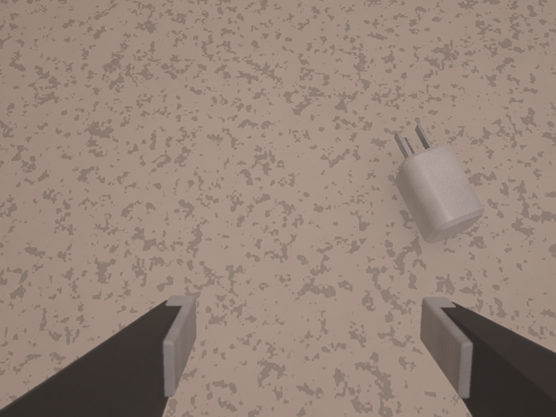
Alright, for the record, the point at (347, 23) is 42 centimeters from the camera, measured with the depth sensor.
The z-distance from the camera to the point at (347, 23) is 42 centimeters.
